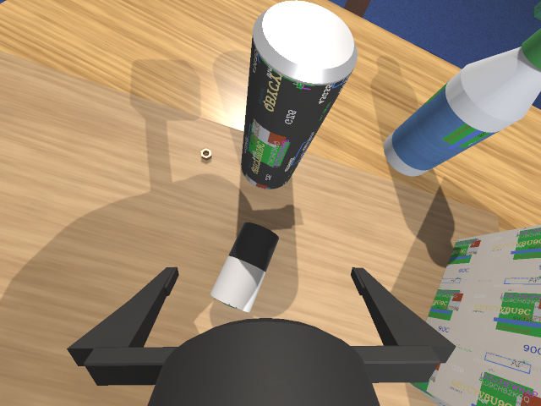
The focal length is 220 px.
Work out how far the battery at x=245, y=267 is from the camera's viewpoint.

0.162 m.

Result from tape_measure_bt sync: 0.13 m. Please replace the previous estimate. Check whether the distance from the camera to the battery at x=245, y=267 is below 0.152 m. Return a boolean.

True

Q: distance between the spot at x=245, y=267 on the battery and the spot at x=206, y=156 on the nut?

0.093 m.

